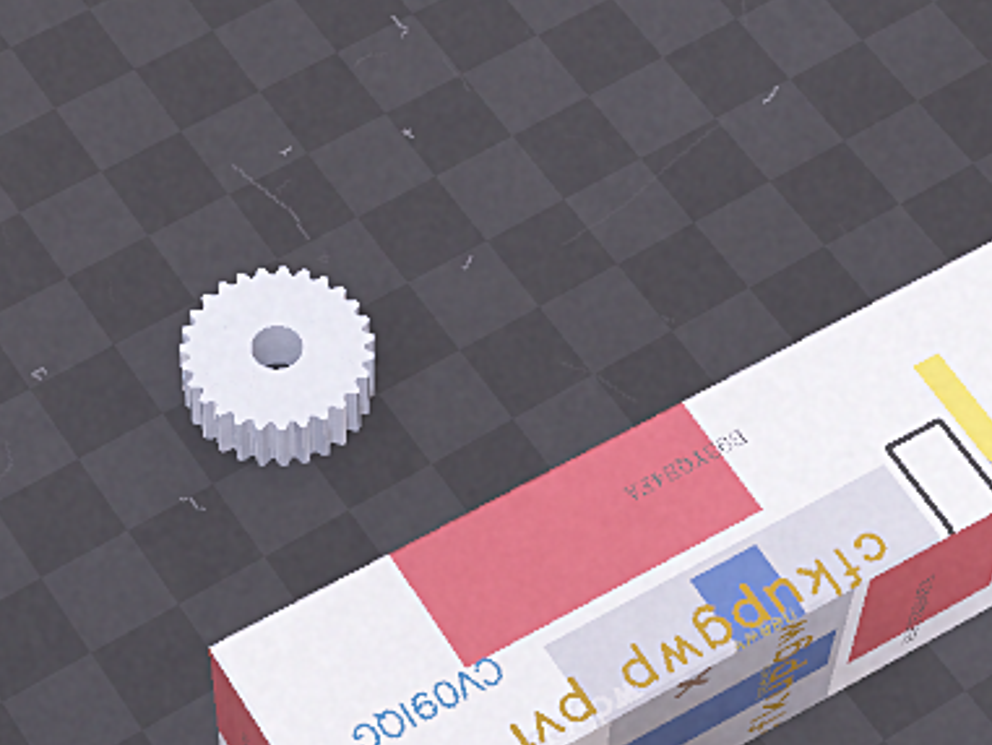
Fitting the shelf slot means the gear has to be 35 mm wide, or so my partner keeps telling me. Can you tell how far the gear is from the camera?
The camera depth at the gear is 575 mm.
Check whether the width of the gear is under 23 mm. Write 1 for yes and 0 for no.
0
